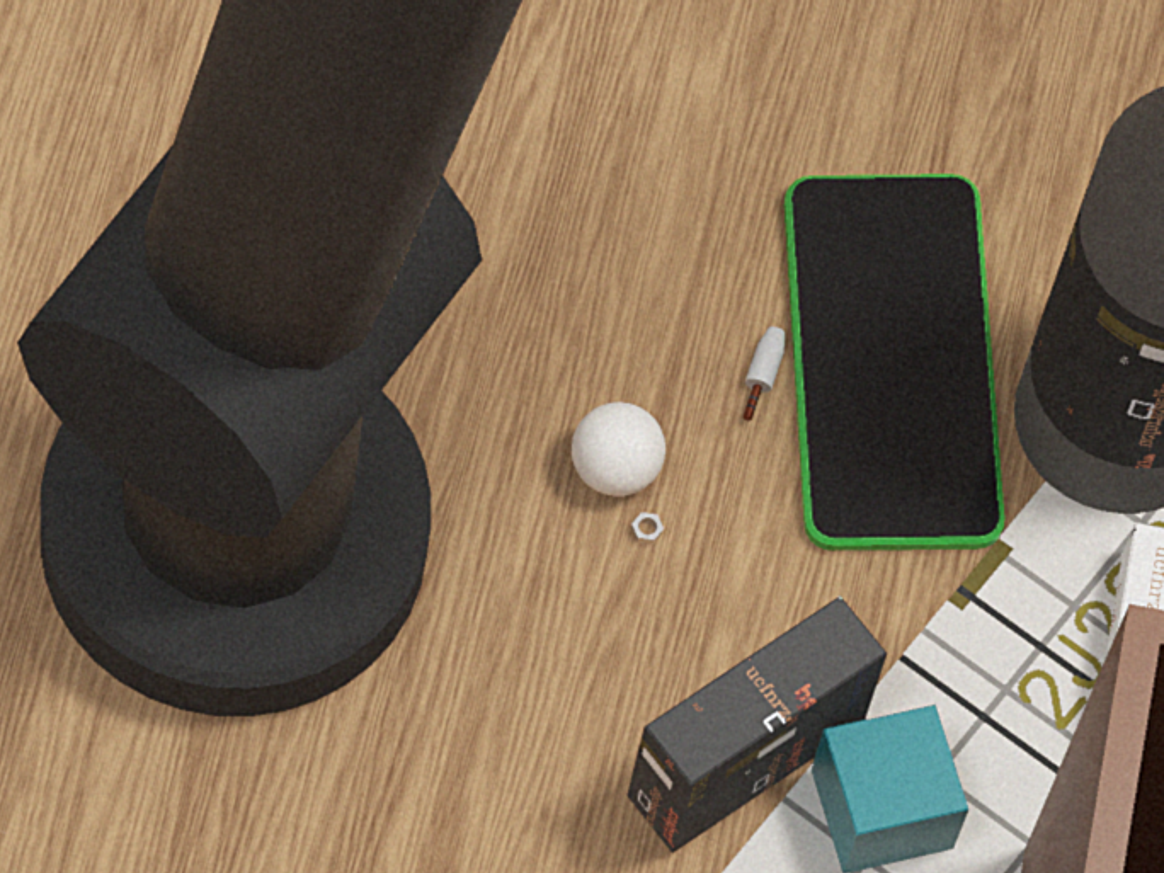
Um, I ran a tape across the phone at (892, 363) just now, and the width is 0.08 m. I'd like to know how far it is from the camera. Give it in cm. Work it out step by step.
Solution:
True span = 8.0 cm, as given
Edge pixels: (795, 368), (991, 356)
Span in pixels = sqrt((991 - 795)**2 + (368 - 356)**2) = 196 px
Focal length ~ 6160 px
Depth = focal length * true span / span in pixels = 6160 * 8.0 / 196 = 251.4 cm
